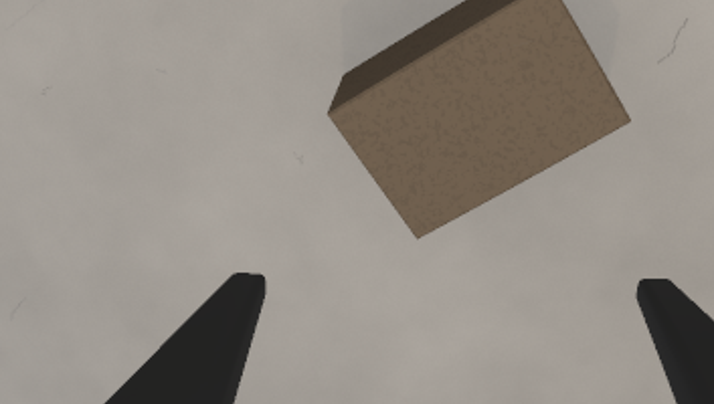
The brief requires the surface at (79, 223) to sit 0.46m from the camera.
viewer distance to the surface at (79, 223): 0.29m.
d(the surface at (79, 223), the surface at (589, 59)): 0.19m.
